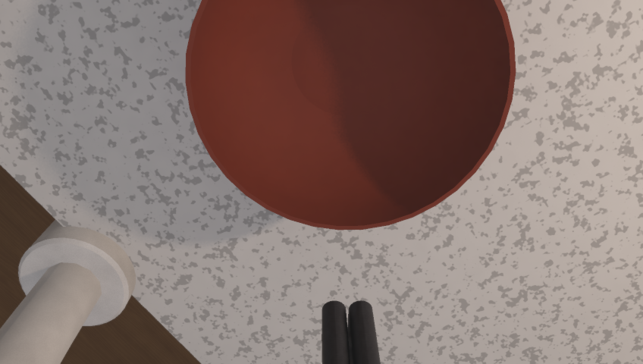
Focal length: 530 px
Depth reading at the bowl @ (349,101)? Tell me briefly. The bowl @ (349,101) sits about 0.376 m away.
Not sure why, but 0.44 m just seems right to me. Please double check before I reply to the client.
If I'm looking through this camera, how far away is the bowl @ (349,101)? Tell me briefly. About 0.376 m.
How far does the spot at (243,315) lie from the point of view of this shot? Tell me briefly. Close to 0.472 m.
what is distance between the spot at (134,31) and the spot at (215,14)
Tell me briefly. I'd say 0.084 m.
